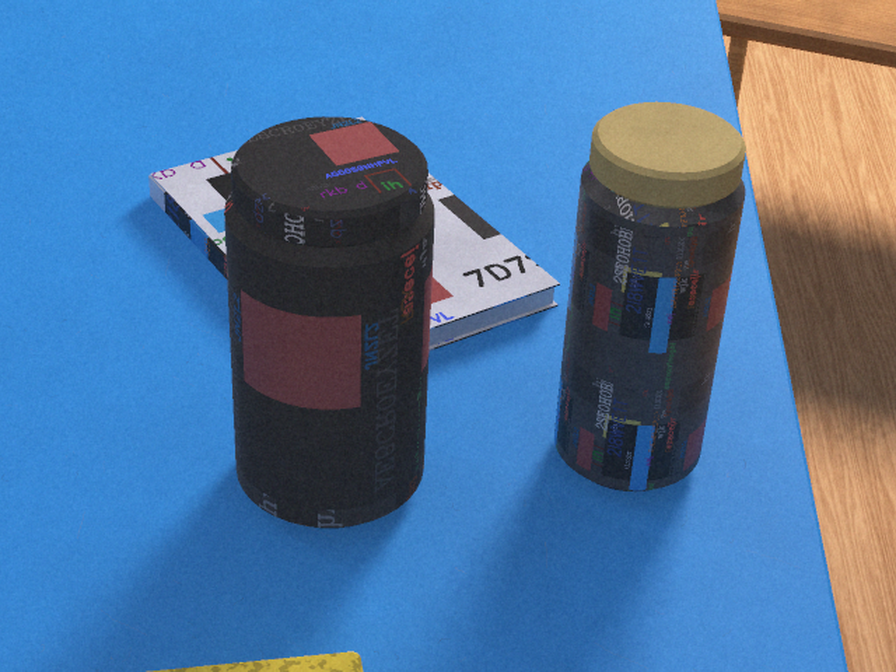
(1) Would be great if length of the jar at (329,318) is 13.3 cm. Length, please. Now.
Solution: It's 15.8 cm long.
